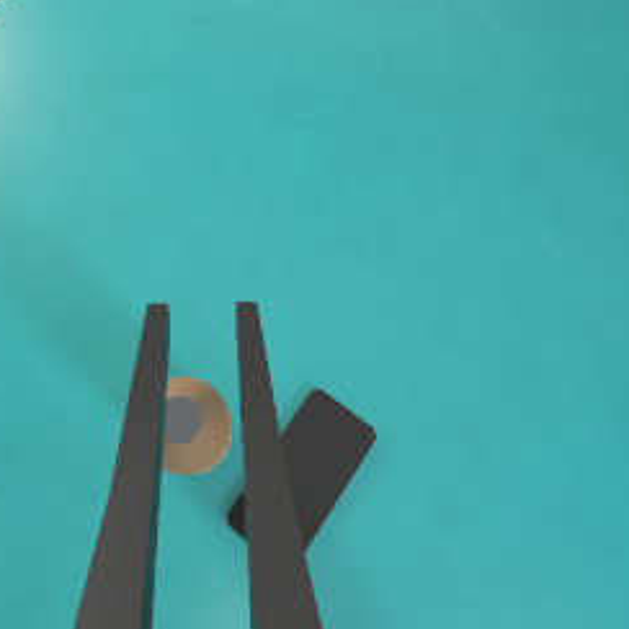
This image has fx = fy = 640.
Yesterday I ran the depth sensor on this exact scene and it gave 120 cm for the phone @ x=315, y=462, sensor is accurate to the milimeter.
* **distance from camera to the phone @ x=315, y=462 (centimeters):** 120
